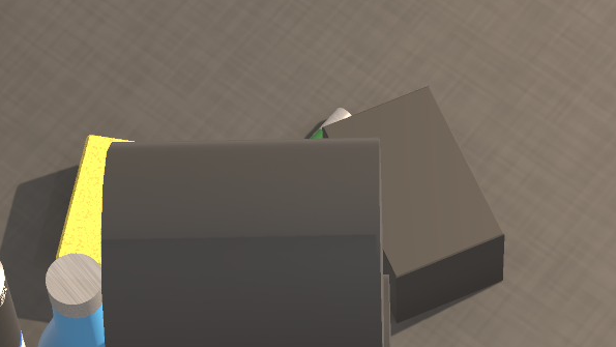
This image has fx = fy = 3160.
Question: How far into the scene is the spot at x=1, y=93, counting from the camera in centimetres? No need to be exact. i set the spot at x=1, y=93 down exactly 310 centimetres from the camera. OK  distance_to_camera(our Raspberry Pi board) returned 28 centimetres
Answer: 310 centimetres.

